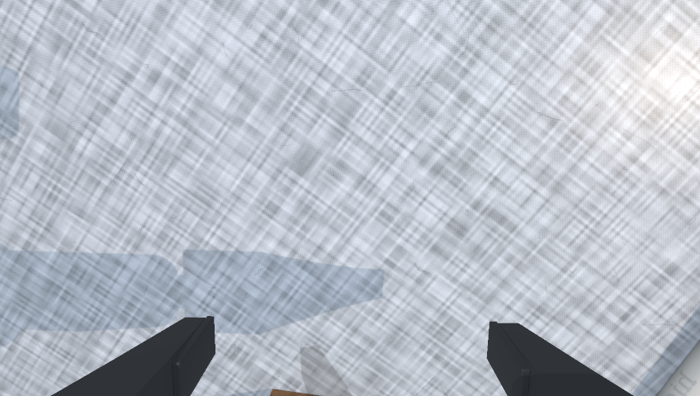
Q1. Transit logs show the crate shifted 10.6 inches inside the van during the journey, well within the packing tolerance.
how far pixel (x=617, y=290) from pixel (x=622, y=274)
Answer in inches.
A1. 0.3 inches

